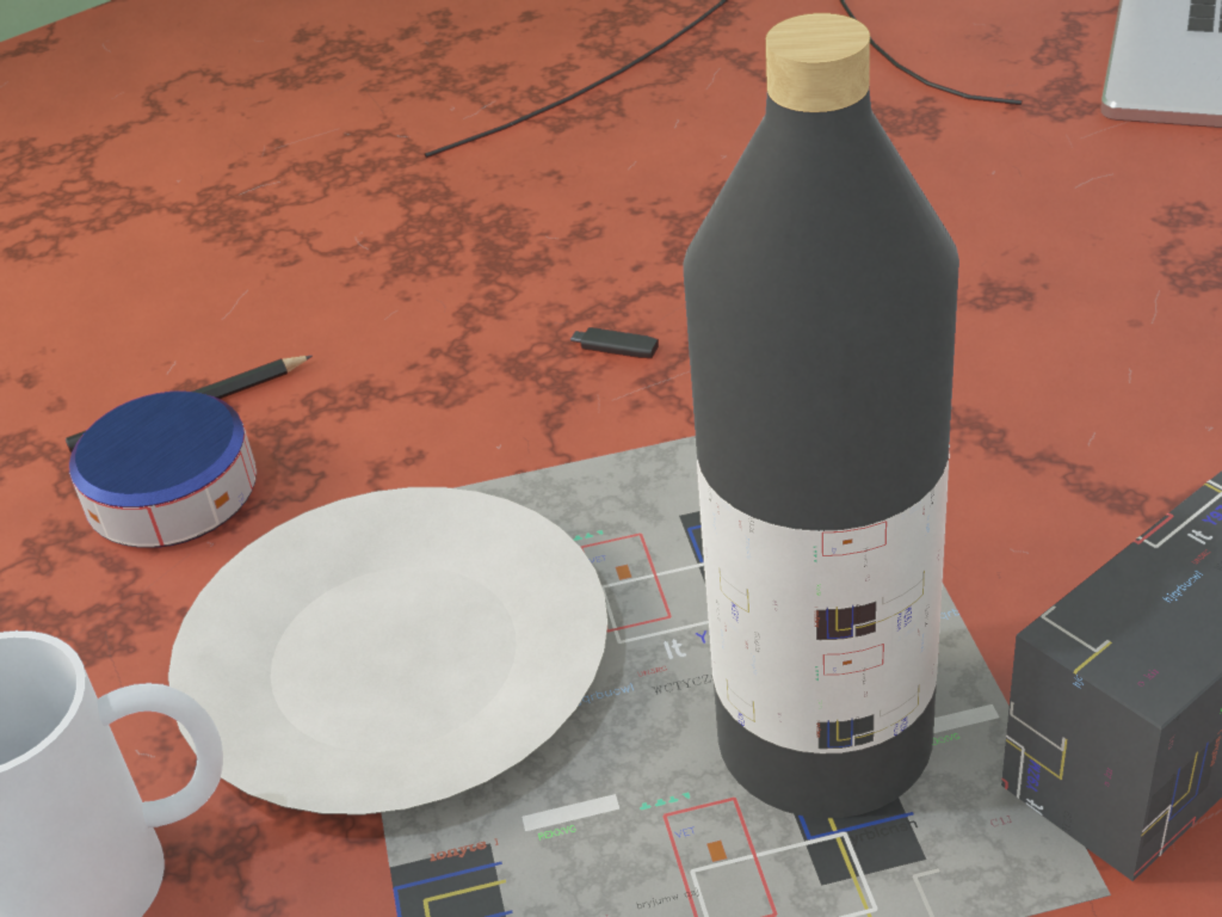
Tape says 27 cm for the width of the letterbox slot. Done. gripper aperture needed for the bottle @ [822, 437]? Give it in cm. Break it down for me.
Depth ≈ 56.4 cm
Edges: (693, 415), (950, 415)
Size in the image = 950 - 693 = 257 px
Focal length ≈ 1700 px
Actual size = depth × size in the image / focal length = 56.4 × 257 / 1700 = 8.5 cm
